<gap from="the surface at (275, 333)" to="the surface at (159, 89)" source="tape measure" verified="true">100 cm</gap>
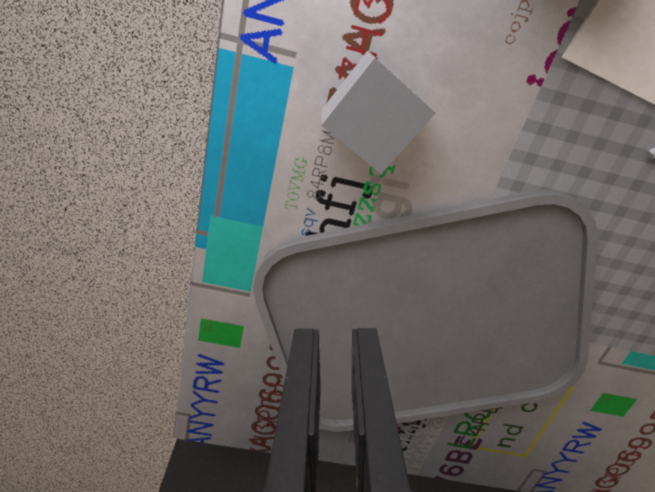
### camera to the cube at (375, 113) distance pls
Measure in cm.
28.8

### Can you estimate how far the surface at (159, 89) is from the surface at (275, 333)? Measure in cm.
100

